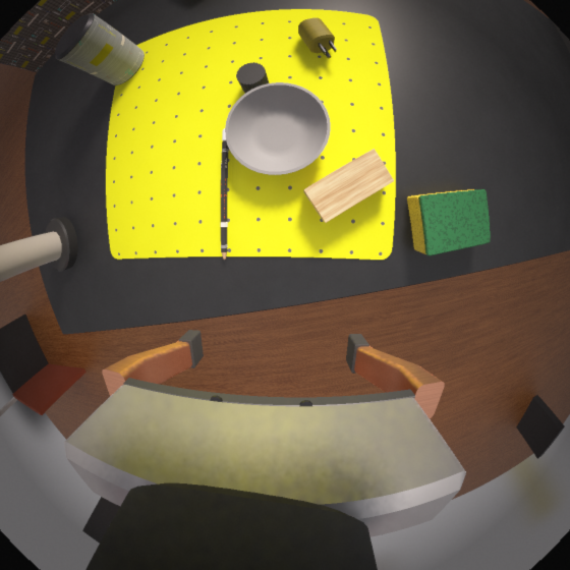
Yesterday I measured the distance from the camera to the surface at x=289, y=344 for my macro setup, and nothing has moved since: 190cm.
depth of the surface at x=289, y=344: 190cm
